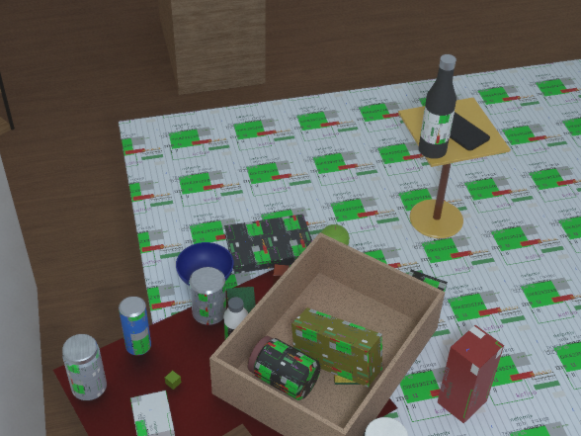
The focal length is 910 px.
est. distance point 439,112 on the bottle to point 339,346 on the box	0.51m
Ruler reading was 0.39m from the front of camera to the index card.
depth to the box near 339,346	1.77m
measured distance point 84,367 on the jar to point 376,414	0.57m
